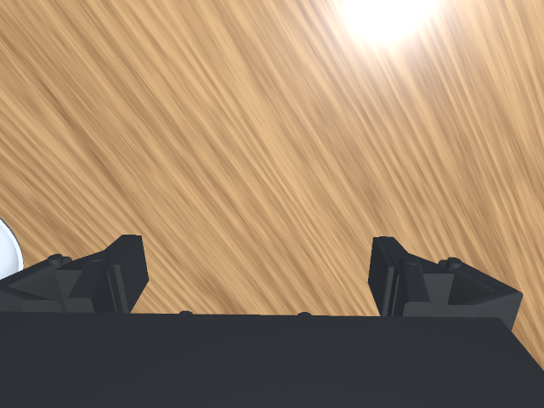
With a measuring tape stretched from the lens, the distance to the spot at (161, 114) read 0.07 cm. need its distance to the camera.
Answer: It looks closer to 21.6 cm, so I'd double-check that 0.07 cm.
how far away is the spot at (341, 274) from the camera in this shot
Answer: 25.5 cm
